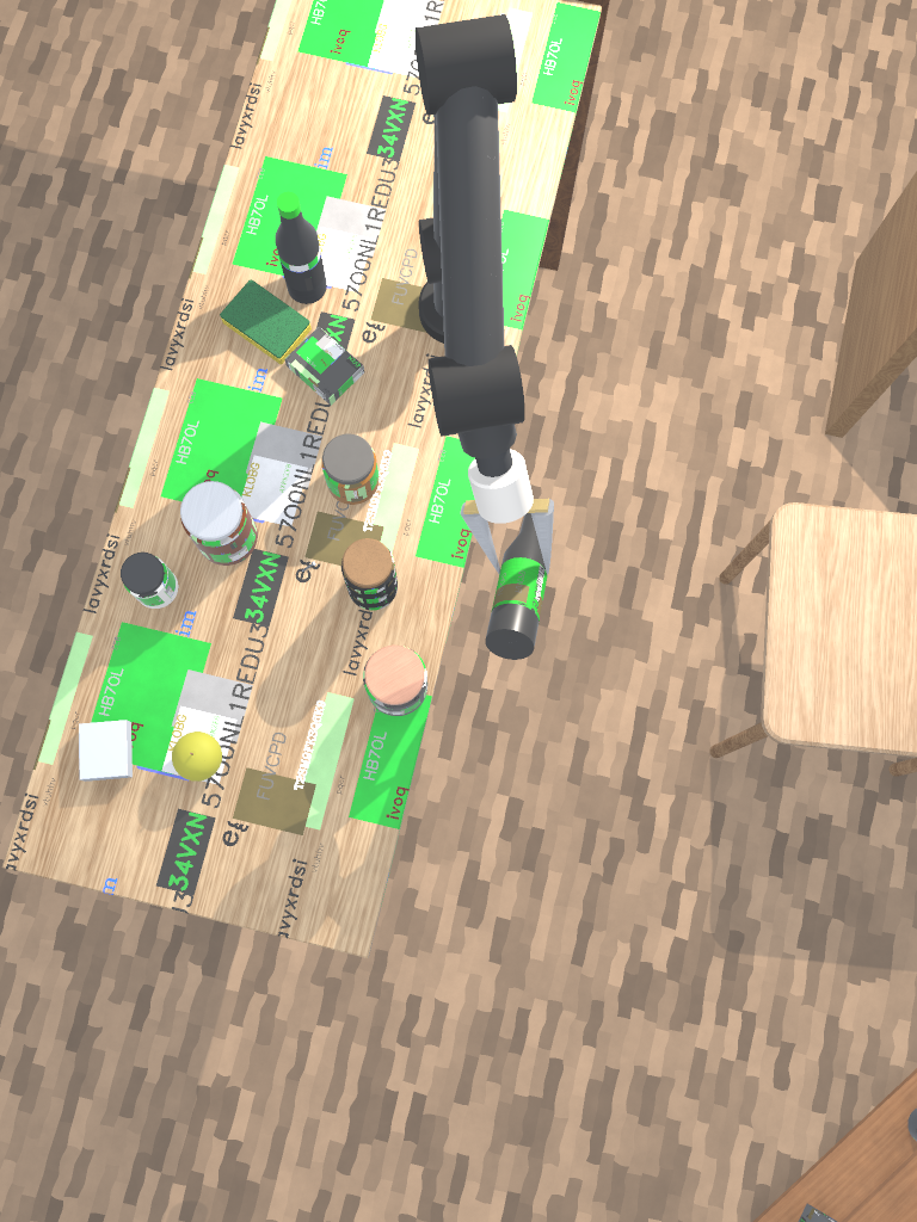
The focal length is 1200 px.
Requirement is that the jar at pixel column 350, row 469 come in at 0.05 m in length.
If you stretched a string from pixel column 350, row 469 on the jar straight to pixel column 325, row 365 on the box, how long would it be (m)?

About 0.2 m

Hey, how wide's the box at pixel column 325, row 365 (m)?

About 0.1 m

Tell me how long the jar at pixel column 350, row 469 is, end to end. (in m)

About 0.1 m

